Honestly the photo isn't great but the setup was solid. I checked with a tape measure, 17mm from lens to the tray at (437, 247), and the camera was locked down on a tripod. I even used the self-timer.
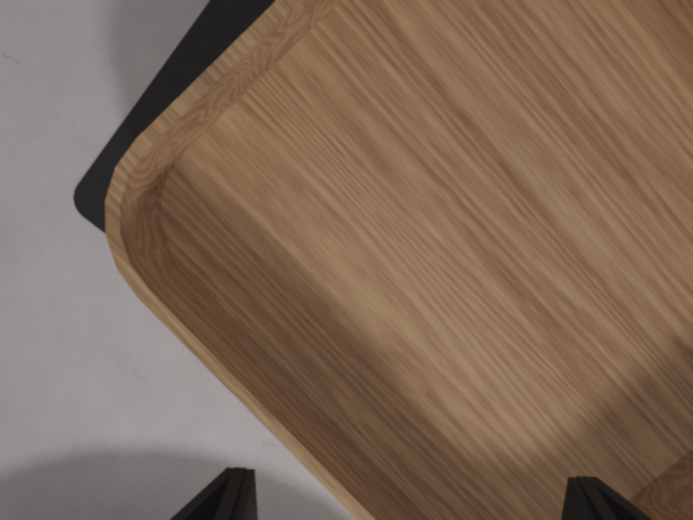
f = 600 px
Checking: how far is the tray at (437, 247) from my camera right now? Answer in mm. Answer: 17mm can't be right. It looks like about 216mm.
